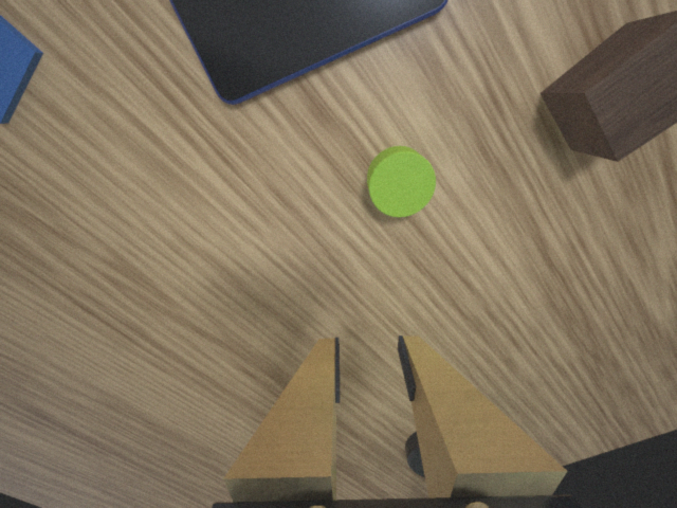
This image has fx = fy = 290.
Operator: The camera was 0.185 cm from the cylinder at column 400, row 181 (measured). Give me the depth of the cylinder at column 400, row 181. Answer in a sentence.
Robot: 0.185 cm can't be right. It looks like about 0.185 metres.
